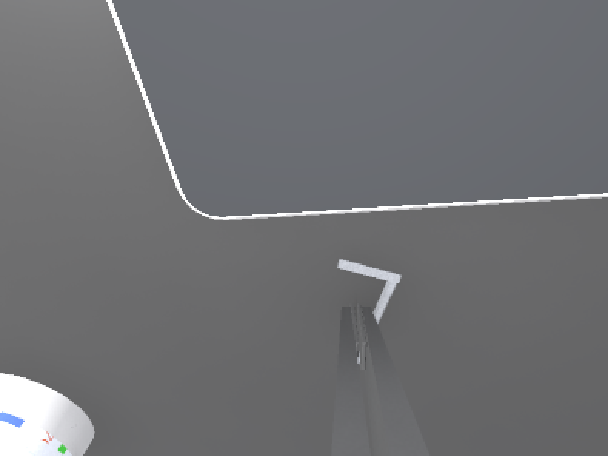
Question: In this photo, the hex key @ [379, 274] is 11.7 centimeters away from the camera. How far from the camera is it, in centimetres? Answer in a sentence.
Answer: The hex key @ [379, 274] sits 11.7 centimeters from the camera.

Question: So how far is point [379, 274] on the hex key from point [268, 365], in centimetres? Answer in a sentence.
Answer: The 3D distance between point [379, 274] on the hex key and point [268, 365] comes to 6.2 centimeters.

